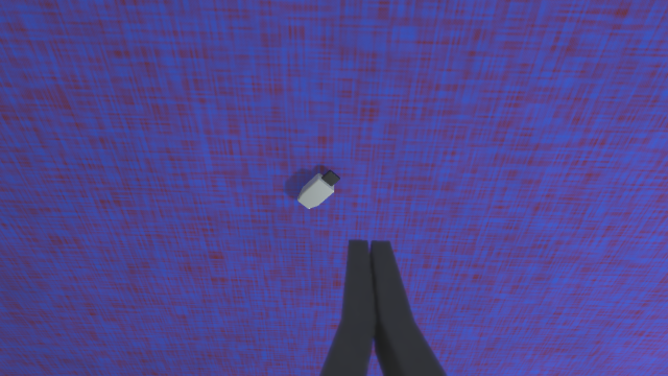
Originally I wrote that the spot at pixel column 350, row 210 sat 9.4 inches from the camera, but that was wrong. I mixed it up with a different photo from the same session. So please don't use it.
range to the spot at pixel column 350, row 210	8.4 inches
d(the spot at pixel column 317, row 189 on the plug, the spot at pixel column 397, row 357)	5.5 inches
